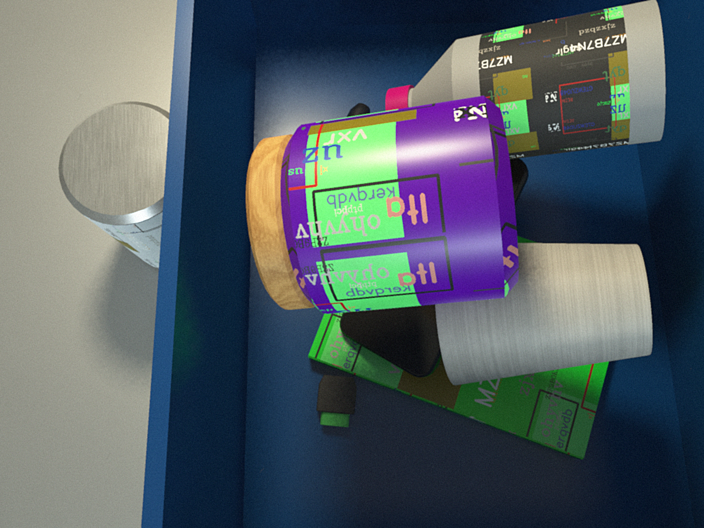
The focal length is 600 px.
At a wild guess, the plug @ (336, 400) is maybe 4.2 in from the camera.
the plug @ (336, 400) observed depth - 15.2 in
